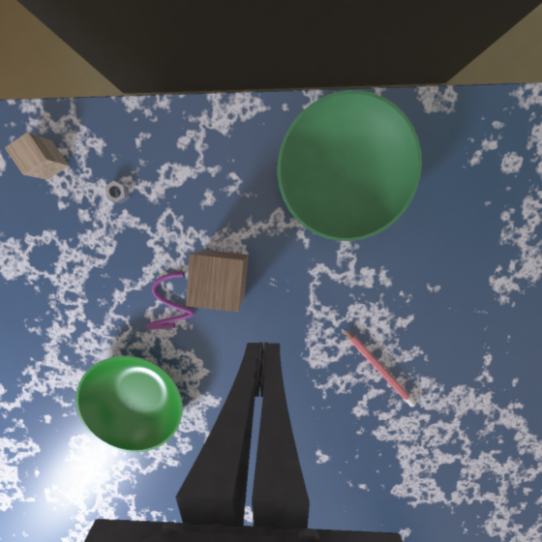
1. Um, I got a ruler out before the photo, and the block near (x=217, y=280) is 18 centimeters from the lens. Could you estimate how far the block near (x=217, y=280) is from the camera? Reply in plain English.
That's 18 centimeters.
